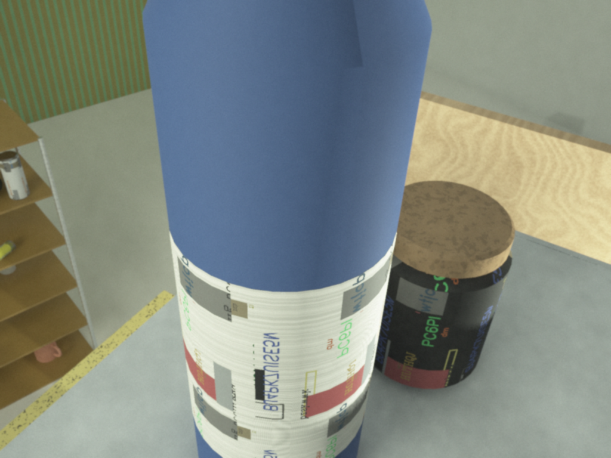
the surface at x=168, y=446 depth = 32.3 cm
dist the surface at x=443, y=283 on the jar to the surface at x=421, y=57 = 15.6 cm
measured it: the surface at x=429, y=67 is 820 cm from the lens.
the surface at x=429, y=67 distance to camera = 820 cm
